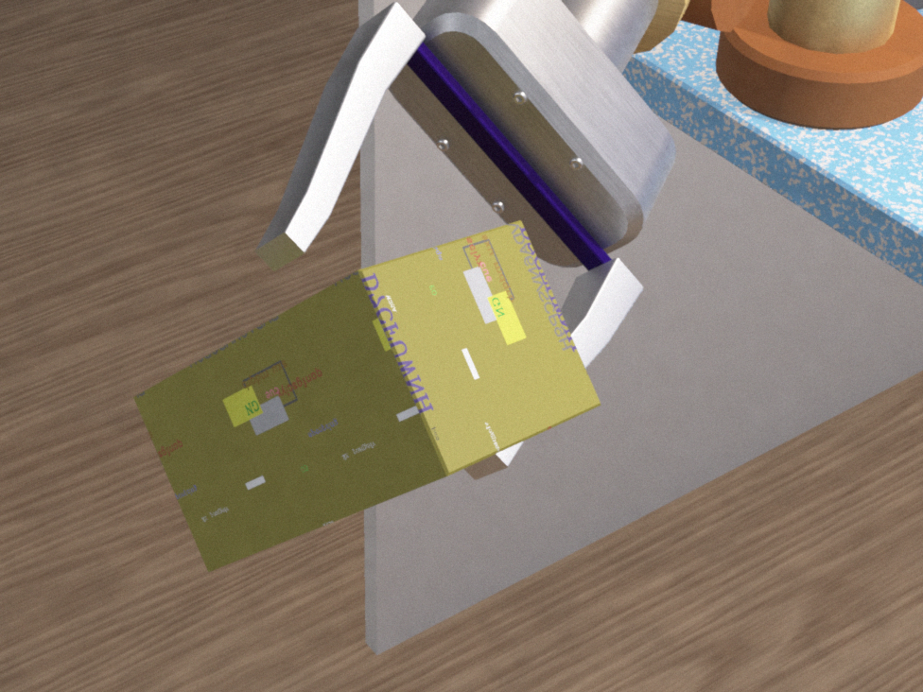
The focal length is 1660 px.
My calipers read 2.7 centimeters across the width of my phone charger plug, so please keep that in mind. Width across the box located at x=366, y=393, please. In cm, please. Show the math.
Distance from the camera ≈ 49.6 cm
Edge pixels: (320, 291), (406, 492)
Size in pixels = √((406 − 320)² + (492 − 291)²) = 219 px
Actual size = distance from the camera × size in pixels / focal length = 49.6 × 219 / 1660 = 6.5 cm
